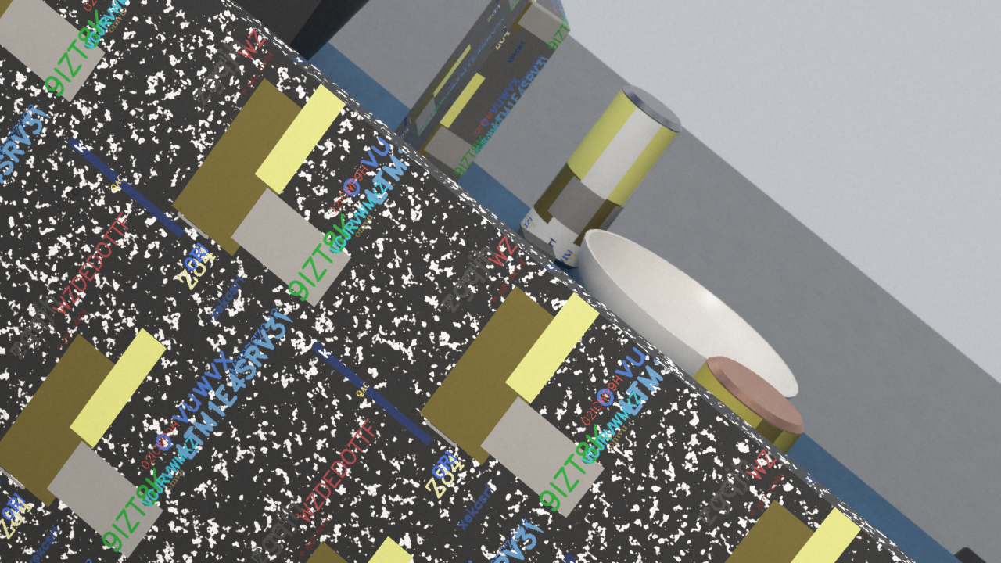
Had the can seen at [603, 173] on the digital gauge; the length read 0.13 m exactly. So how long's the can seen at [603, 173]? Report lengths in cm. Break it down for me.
True span ≈ 13.0 cm (your figure)
There's nothing to calculate: the length is 13.0 cm.
